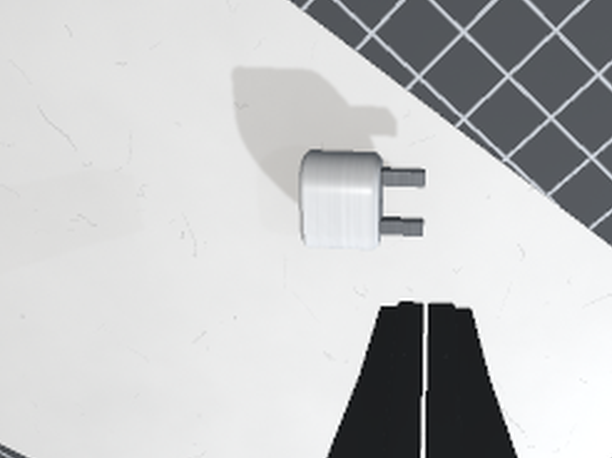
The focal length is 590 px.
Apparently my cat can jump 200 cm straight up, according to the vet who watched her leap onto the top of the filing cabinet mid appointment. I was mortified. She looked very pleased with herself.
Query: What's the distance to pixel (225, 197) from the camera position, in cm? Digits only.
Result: 26.5
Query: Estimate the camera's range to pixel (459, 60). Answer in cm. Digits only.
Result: 21.4
